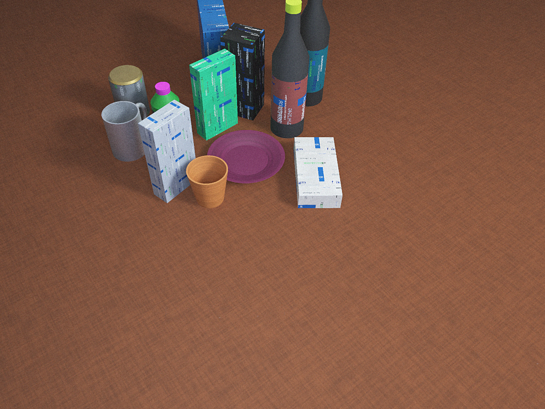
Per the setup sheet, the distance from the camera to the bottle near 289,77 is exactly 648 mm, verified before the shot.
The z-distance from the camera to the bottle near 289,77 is 648 mm.
